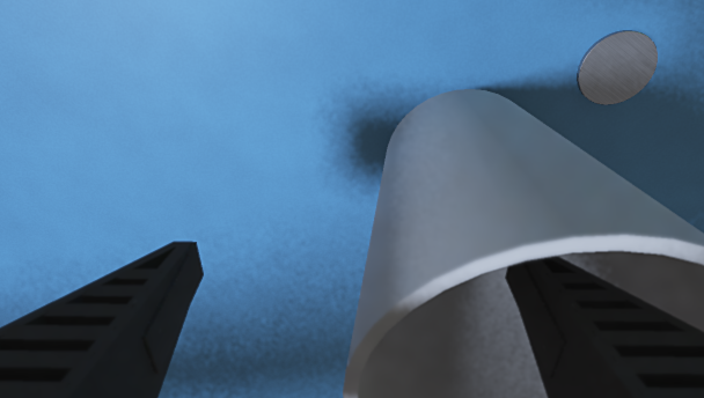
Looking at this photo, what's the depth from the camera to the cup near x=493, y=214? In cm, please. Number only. 7.4
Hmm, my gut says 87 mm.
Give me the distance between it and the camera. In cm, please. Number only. 7.4
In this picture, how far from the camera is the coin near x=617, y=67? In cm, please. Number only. 14.3
